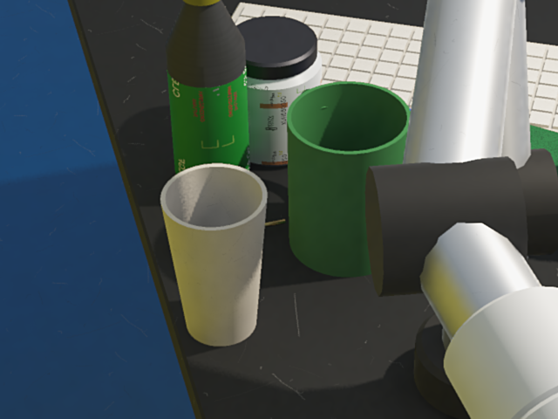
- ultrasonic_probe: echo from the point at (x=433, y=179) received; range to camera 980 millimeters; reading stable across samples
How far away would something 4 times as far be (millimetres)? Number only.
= 3920
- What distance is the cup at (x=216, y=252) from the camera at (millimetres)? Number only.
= 1316
